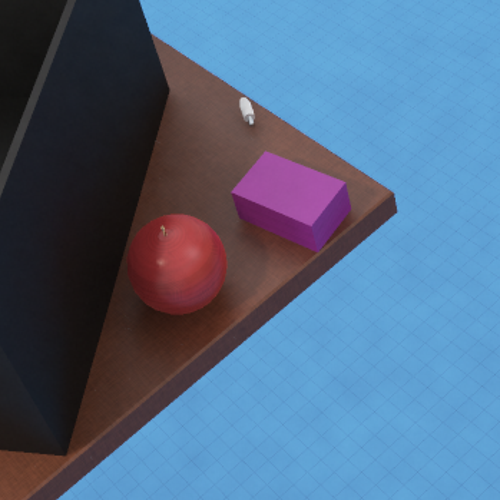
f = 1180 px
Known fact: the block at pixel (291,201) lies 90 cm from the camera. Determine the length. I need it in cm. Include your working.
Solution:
Distance = 90.0 cm (as stated)
Edge pixels: (242, 178), (342, 221)
Span in pixels = √((342 − 242)² + (221 − 178)²) = 109 px
True span = distance × span in pixels ÷ focal length = 90.0 × 109 ÷ 1180 = 8.3 cm
